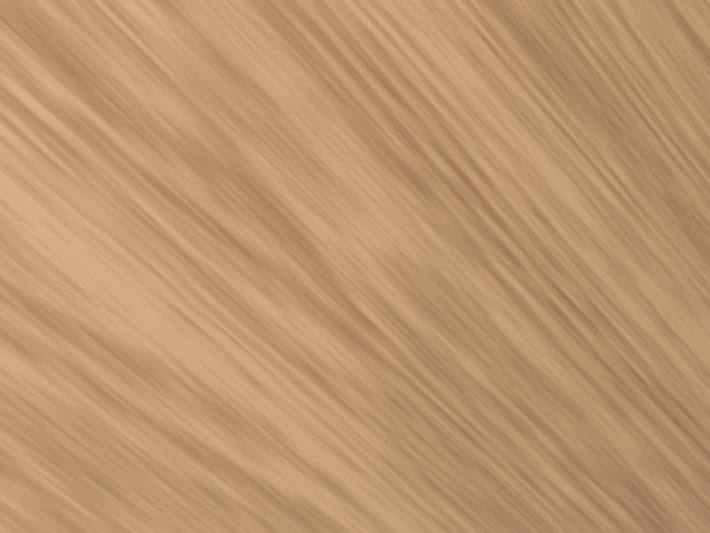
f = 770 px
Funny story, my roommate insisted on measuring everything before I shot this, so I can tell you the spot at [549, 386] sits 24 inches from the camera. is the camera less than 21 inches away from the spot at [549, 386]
no

